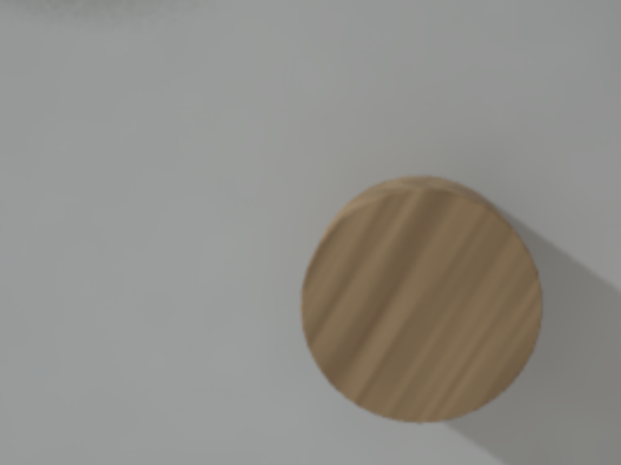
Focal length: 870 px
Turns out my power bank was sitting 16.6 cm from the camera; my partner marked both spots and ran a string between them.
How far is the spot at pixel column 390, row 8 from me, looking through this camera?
Roughly 19.3 cm.
